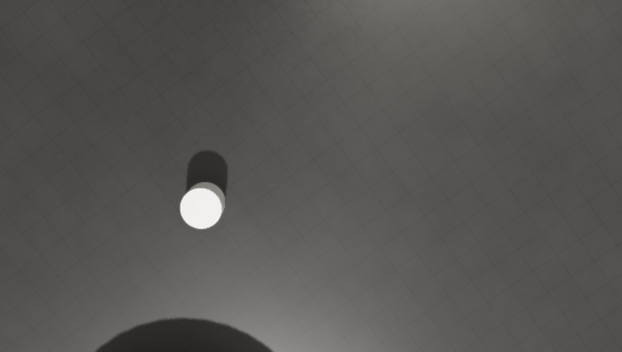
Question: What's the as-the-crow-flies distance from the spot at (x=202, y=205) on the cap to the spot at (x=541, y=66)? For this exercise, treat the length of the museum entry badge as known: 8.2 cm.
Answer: The distance is about 19.3 cm.

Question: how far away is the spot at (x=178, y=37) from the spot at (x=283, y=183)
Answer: My estimate is 9.5 cm.

